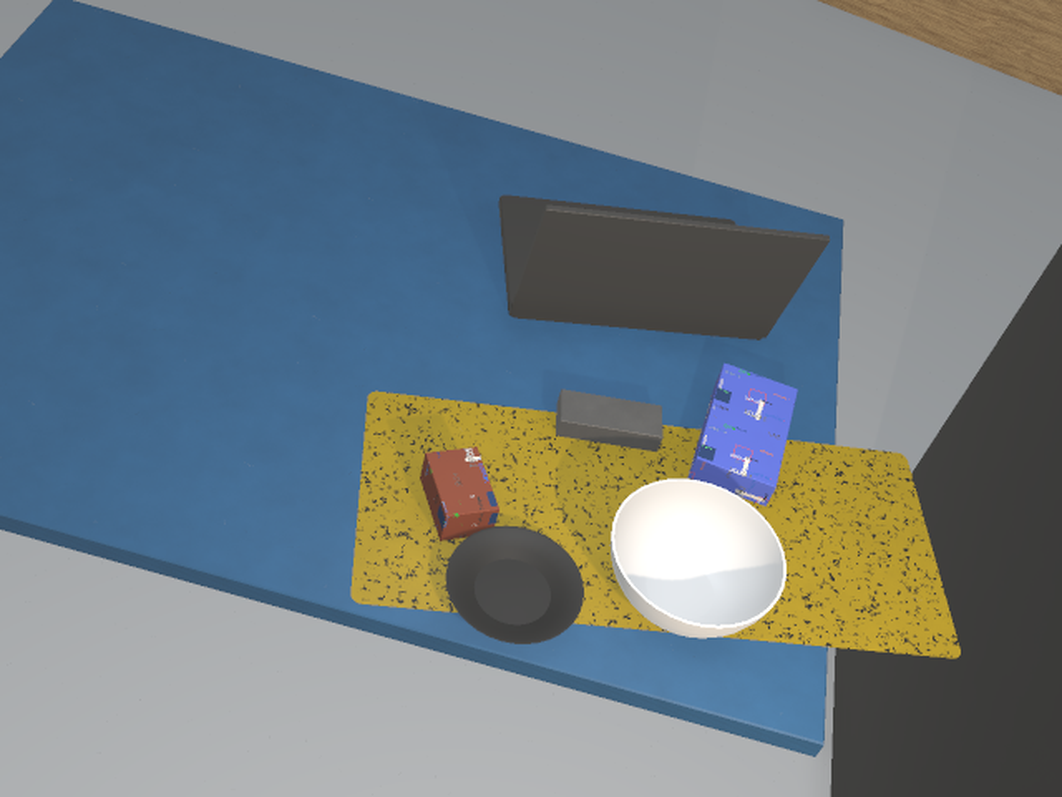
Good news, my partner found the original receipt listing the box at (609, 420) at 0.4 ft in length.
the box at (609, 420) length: 0.4 ft
